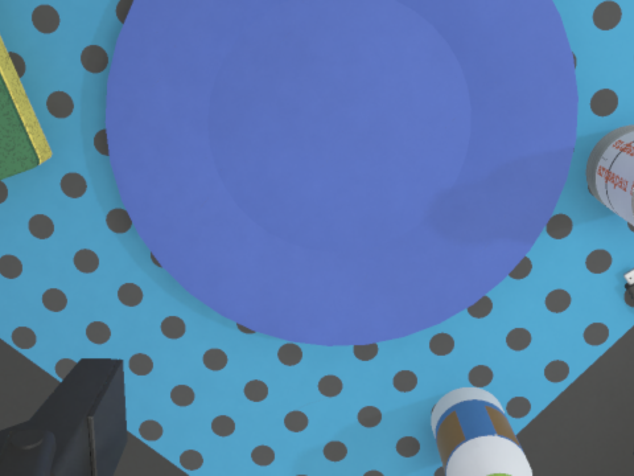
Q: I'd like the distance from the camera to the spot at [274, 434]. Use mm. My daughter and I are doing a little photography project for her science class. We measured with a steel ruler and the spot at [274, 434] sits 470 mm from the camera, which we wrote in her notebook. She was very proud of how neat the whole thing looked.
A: 470 mm.
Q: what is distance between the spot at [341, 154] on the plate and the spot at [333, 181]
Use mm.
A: It comes to 16 mm.
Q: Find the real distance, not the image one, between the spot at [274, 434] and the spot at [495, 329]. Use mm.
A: I get 144 mm.
